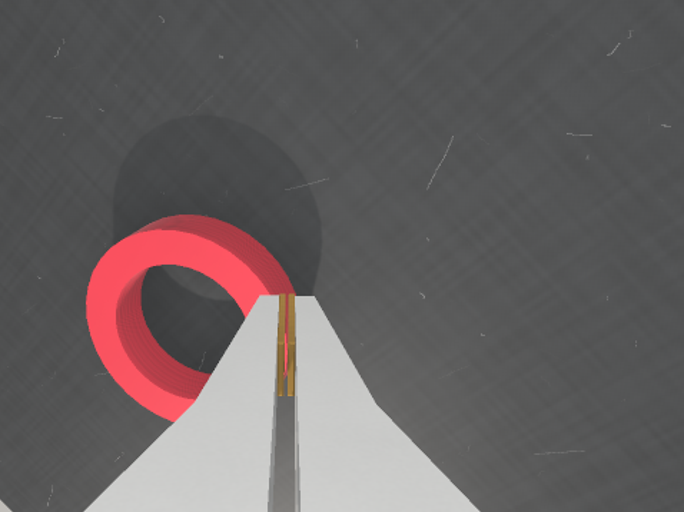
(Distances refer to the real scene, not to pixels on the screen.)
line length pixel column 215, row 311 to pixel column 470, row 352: 131 millimeters.
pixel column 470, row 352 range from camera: 281 millimeters.
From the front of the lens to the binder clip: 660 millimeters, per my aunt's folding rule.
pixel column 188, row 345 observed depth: 319 millimeters.
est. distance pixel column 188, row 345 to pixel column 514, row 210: 185 millimeters.
